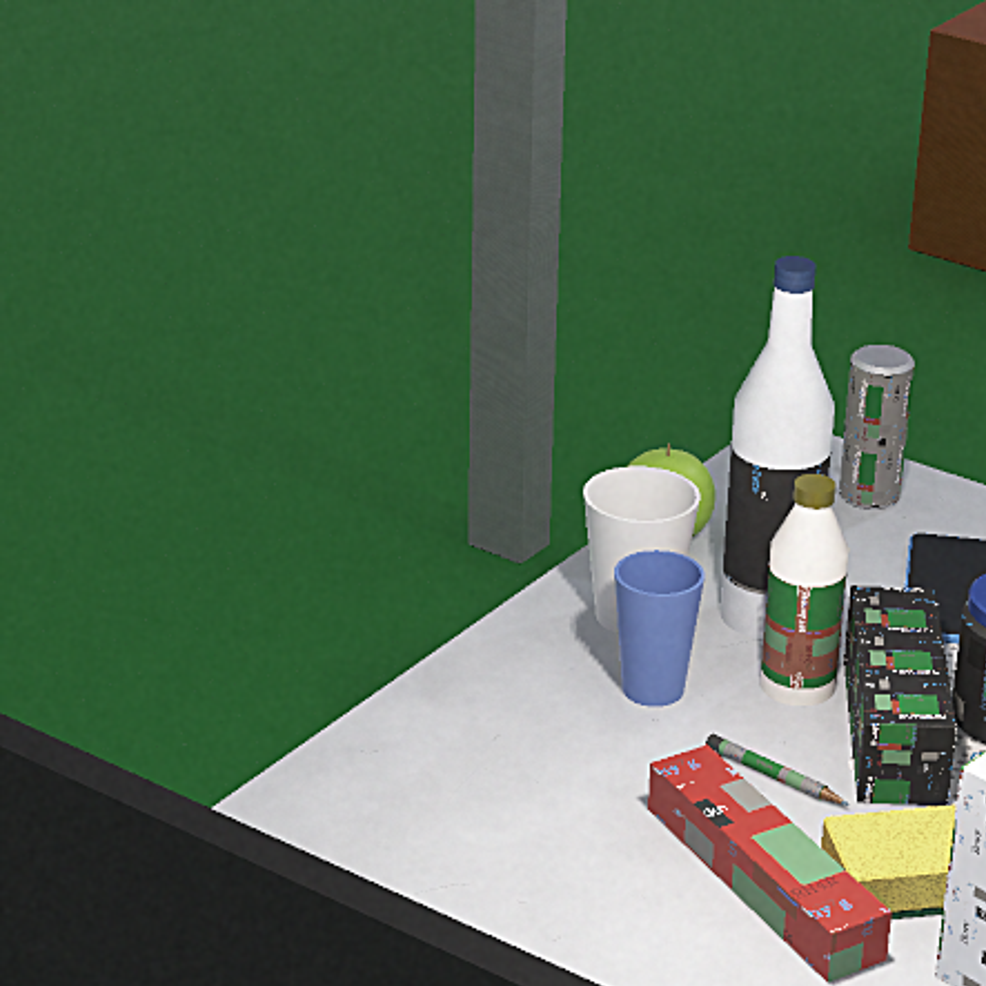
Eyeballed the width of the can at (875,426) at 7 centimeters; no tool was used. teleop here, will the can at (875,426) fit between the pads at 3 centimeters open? no
